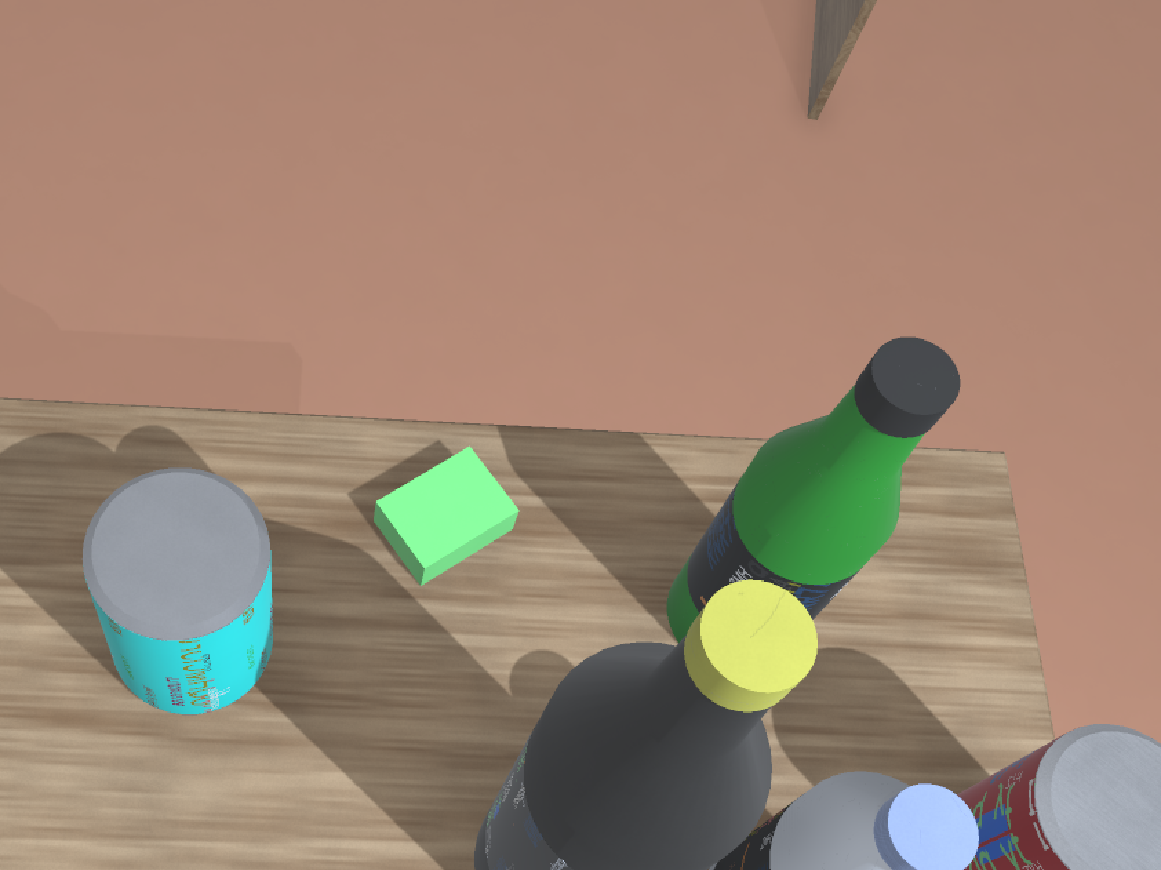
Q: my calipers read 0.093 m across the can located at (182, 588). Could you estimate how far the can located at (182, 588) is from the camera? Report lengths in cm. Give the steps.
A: Physical span: about 9.3 cm (as stated)
Opposite edges: (91, 593), (270, 588)
Span in pixels = sqrt((270 - 91)^2 + (593 - 588)^2) = 179 px
Focal length: about 1450 px
Depth = focal length * physical span / span in pixels = 1450 * 9.3 / 179 = 75.3 cm
